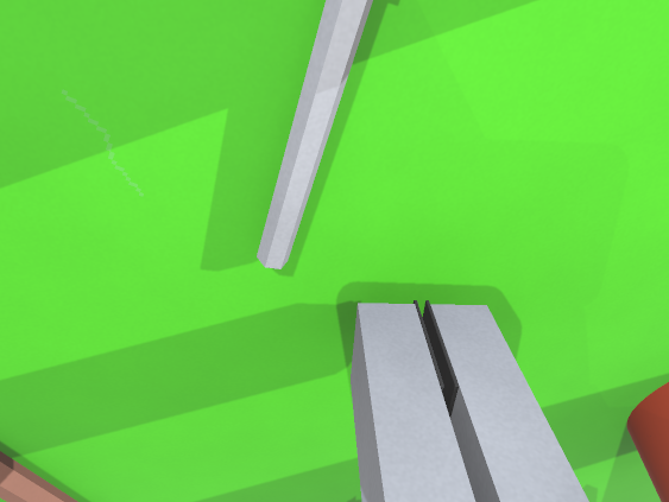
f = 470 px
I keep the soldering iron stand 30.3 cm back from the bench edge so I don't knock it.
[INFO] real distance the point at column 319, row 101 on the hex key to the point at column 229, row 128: 1.6 cm.
